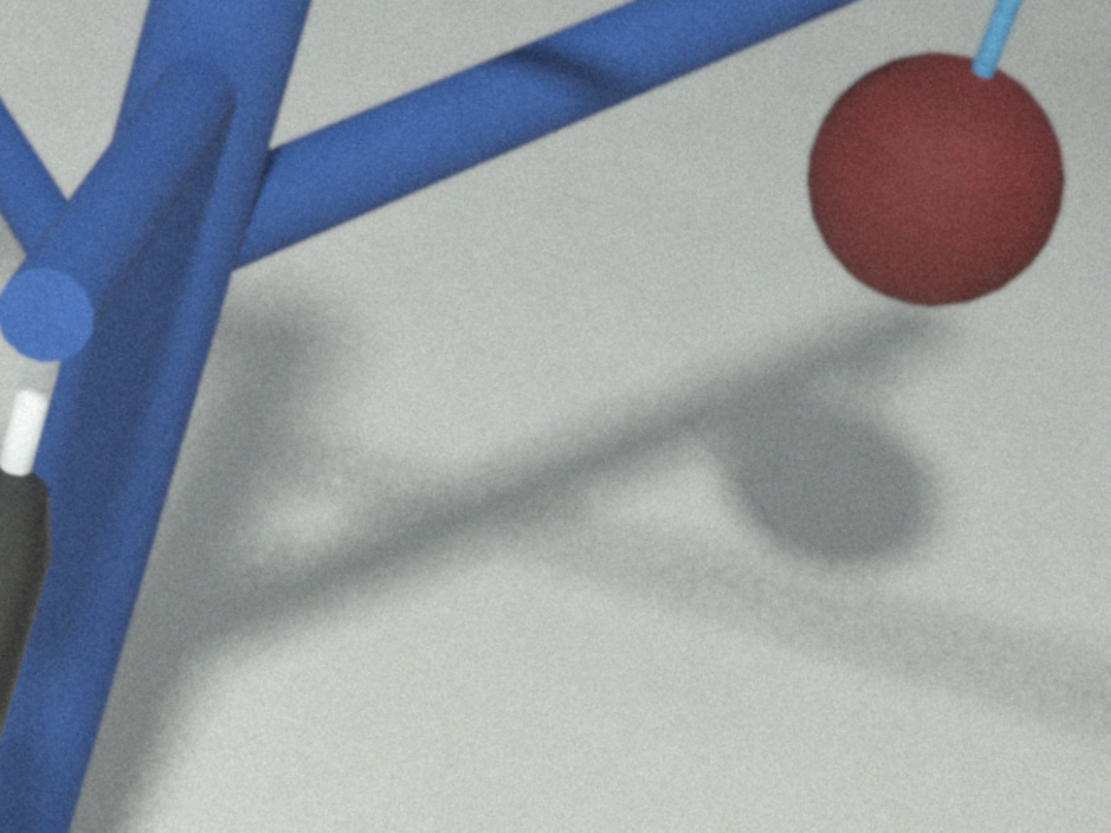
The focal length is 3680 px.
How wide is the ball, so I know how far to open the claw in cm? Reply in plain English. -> The ball measures 3.9 cm across.
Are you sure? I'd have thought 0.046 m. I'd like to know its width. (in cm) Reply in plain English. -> In reality, the ball is 3.9 cm wide.
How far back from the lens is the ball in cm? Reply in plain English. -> The ball sits 55.7 cm from the camera.
